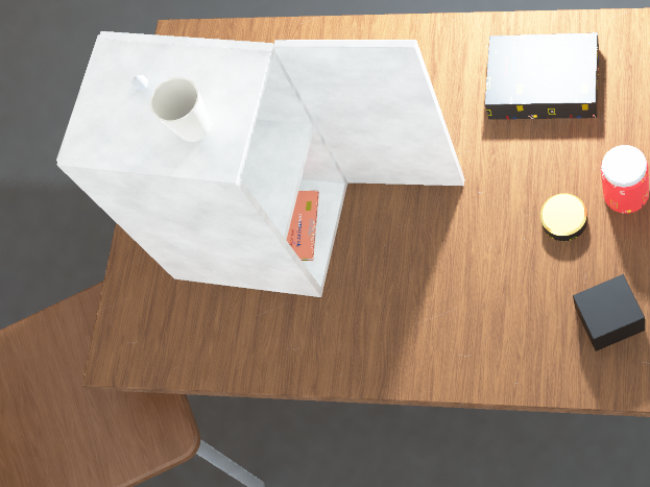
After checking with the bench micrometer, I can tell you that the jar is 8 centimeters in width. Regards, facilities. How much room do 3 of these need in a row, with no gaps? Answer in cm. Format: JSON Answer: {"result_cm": 24}
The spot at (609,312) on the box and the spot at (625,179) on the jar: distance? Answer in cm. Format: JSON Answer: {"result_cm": 23}
